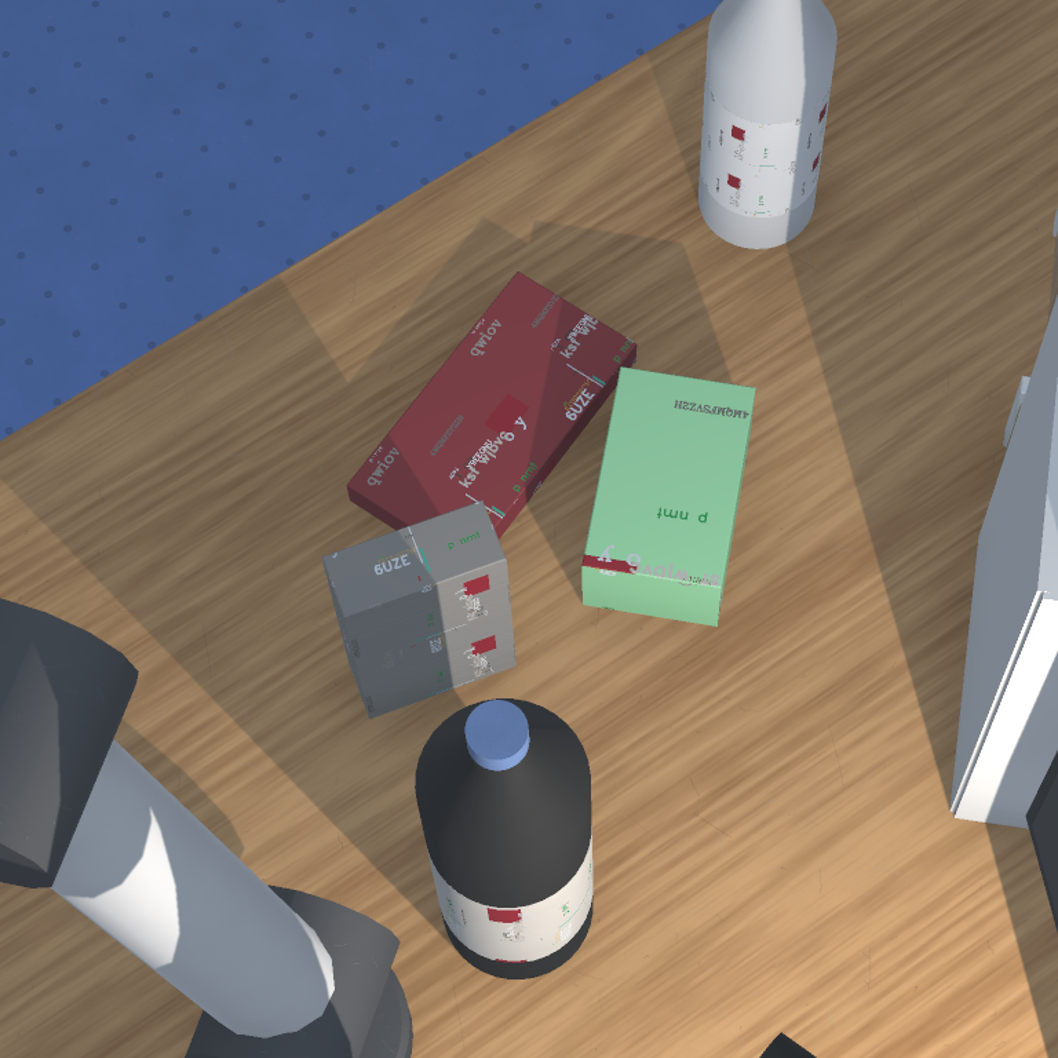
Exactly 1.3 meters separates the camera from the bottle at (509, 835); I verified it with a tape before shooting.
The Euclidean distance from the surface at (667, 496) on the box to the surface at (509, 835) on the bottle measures 0.3 meters.
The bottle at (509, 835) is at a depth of 1.3 meters.
